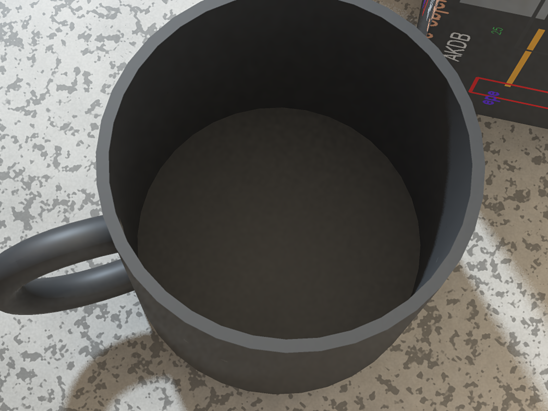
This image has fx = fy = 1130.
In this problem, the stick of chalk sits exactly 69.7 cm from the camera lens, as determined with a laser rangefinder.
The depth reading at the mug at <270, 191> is 34.6 cm.
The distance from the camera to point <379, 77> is 30.7 cm.
